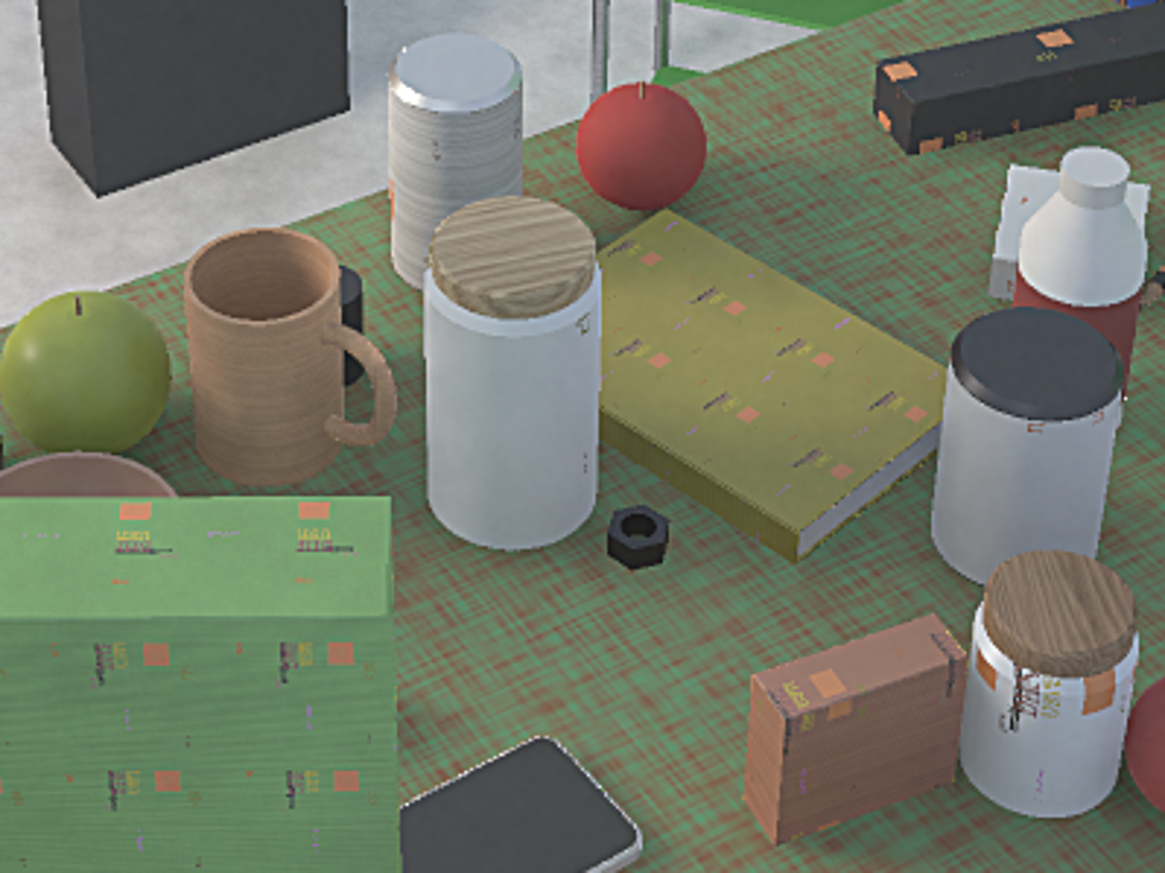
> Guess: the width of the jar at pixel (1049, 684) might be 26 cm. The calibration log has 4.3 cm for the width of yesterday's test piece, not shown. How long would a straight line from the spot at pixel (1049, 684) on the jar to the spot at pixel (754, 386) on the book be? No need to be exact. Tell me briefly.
Straight line: 27 cm.
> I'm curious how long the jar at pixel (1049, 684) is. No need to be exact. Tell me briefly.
close to 11 cm
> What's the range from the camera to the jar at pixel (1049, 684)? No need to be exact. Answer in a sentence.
It's about 114 cm away.
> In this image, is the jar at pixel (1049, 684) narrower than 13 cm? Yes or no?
yes
